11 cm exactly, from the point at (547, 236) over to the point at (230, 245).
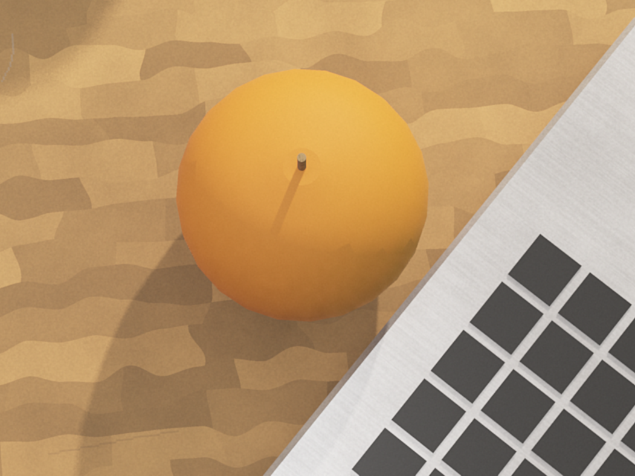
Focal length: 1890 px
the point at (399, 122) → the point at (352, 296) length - 5 cm
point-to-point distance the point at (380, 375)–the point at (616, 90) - 12 cm
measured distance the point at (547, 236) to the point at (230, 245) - 11 cm
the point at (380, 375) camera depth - 59 cm
